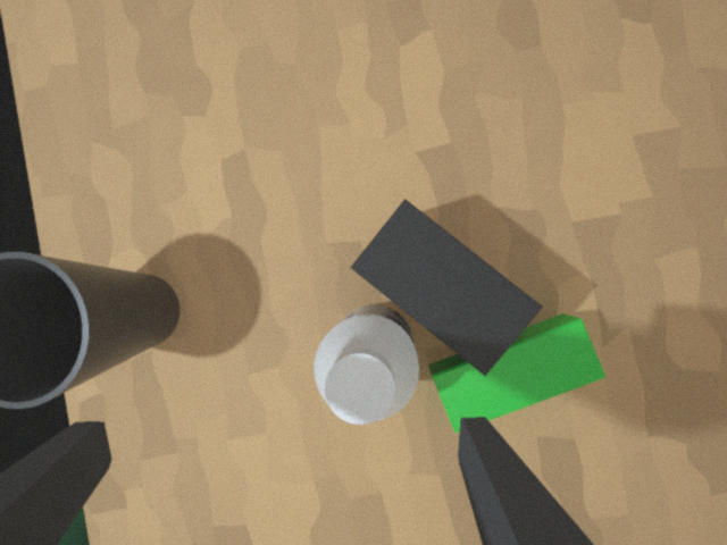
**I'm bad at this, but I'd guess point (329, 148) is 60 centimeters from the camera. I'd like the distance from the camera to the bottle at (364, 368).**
Its depth is about 17.9 centimeters.

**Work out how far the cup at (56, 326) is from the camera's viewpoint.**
Looks like 26.5 centimeters.

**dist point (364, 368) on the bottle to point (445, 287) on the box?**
They're about 6.7 centimeters apart.

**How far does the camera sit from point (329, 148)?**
30 centimeters from the camera.

